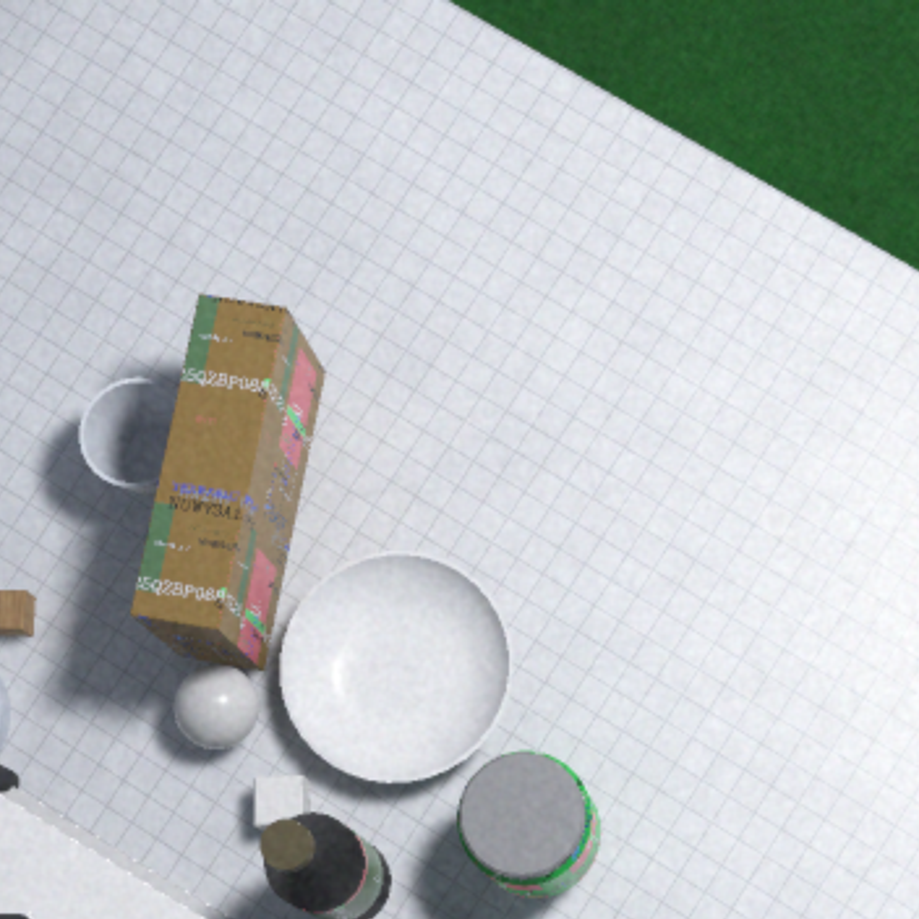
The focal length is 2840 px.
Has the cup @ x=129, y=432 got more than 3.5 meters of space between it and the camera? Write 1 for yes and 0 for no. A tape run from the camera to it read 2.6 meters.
0

